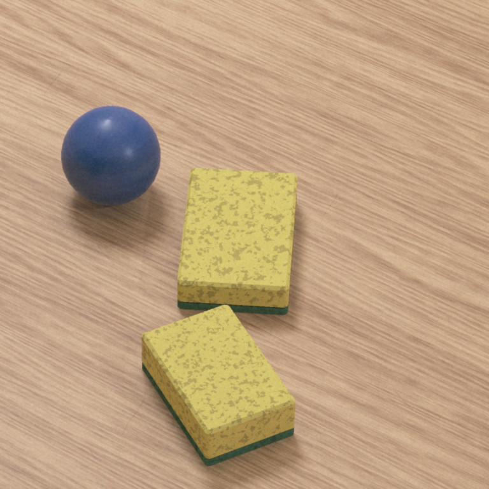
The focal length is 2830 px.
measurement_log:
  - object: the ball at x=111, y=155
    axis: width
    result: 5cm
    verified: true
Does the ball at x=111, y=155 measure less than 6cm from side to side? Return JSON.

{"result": true}

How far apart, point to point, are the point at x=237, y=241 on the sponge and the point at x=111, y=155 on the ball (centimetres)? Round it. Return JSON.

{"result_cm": 8}

